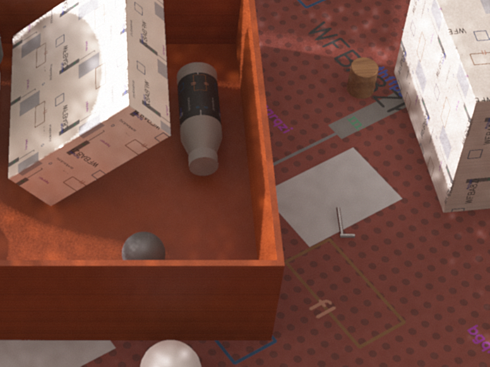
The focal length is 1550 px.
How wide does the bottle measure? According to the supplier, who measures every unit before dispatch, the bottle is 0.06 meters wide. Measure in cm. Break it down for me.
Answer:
Actual size = 6.0 cm (given)
No estimate is needed, so the answer is 6.0 cm.
